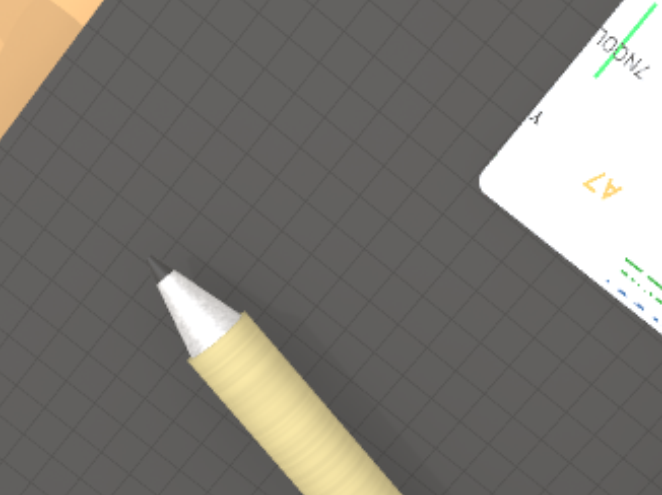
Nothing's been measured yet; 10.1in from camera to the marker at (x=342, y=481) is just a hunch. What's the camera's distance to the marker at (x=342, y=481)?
It's 9.3in away.
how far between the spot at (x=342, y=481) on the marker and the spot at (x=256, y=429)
Roughly 0.8in in a straight line.
